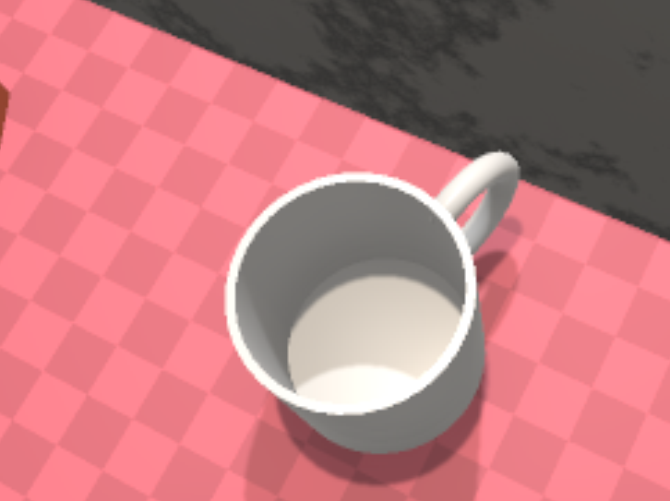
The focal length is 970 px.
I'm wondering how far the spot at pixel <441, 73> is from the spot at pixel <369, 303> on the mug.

Looks like 31.7 cm.

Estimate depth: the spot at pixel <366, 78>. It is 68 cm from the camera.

You said it's 68 cm.

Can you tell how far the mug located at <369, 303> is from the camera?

Depth: 34.8 cm.

